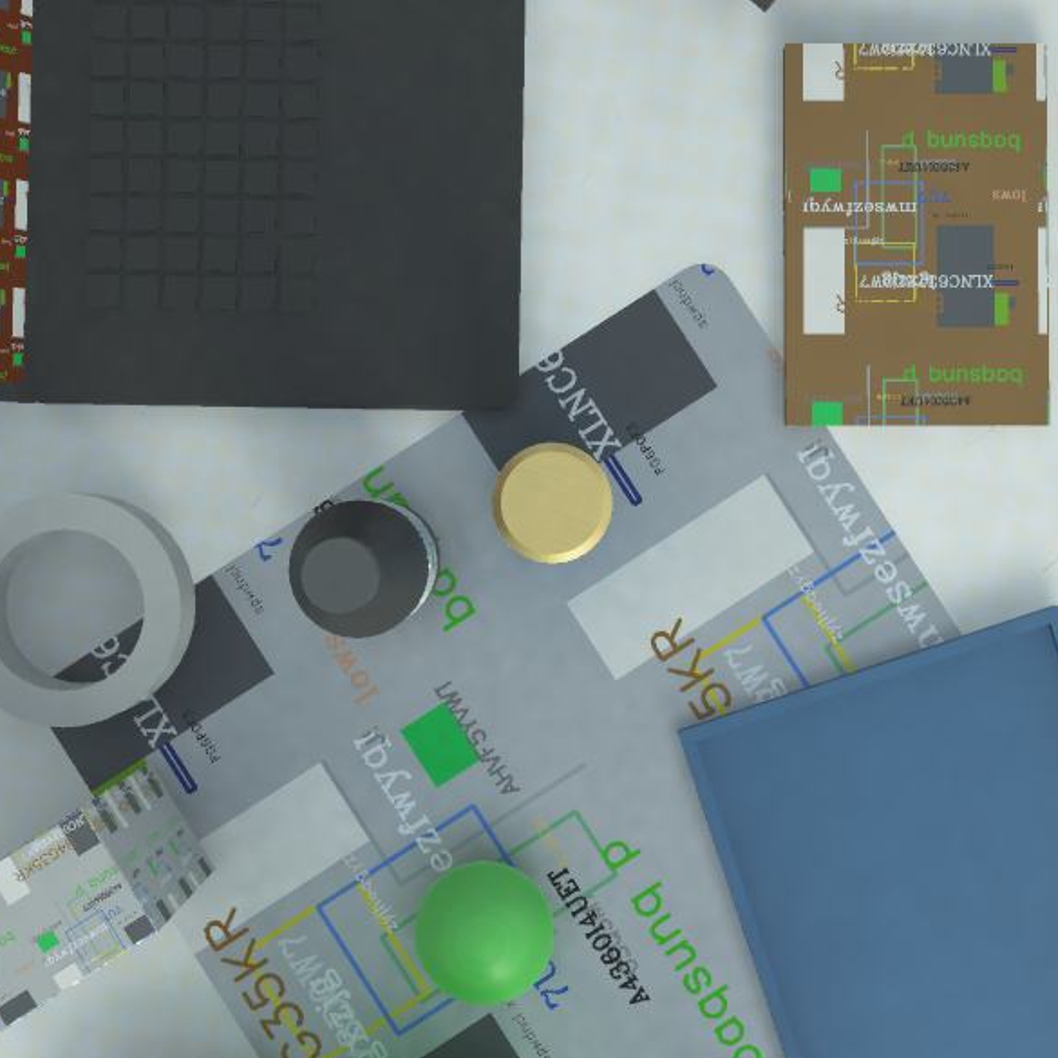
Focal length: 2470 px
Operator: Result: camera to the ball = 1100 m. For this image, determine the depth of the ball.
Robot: Roughly 1141 millimetres. The 1100 m figure must have the wrong number or unit.
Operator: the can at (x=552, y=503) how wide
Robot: about 52 millimetres
